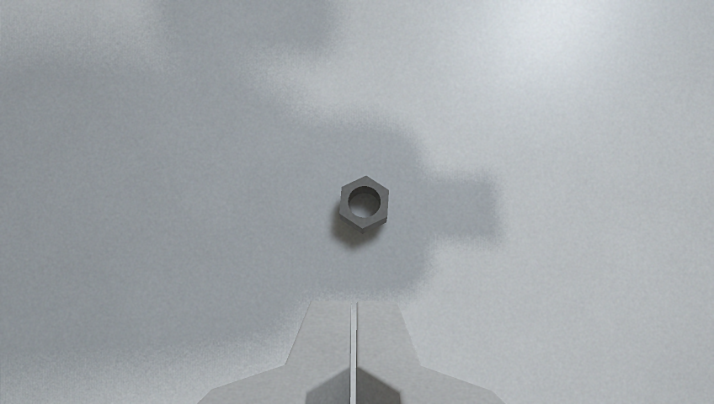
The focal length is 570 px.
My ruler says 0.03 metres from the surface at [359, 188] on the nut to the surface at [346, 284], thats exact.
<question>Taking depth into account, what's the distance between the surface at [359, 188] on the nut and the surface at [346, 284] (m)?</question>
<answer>0.03</answer>
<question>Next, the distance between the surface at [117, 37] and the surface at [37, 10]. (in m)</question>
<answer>0.032</answer>
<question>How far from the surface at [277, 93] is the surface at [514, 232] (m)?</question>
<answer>0.091</answer>
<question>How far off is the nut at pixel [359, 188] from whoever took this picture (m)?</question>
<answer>0.18</answer>
